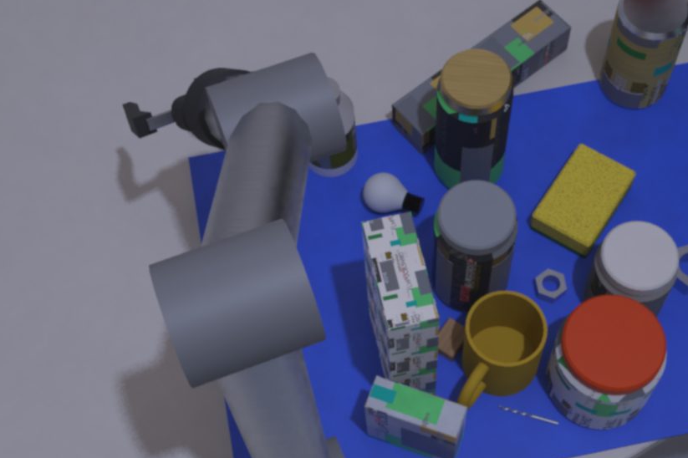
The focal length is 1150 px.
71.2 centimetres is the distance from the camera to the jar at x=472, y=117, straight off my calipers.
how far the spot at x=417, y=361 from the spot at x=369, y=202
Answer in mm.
152
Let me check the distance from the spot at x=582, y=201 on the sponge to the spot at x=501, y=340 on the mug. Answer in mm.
110
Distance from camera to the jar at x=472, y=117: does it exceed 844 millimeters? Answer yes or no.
No
